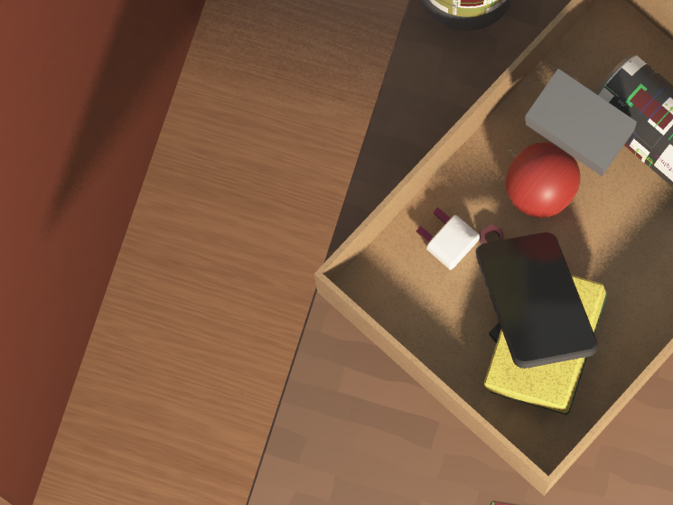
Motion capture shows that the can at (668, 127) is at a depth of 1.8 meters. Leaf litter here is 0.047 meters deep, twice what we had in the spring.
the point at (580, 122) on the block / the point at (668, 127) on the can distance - 0.08 meters
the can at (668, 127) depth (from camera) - 1.8 meters
